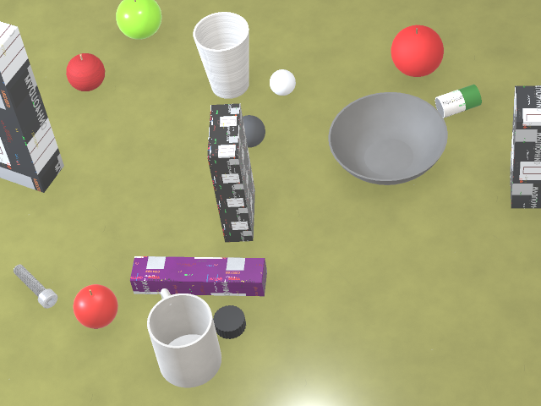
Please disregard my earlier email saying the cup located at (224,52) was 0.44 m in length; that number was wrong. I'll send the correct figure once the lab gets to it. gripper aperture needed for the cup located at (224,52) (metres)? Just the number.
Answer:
0.07
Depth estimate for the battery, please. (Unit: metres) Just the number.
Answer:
2
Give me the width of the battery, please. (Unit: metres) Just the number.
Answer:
0.03
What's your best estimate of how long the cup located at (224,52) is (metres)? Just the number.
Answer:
0.13
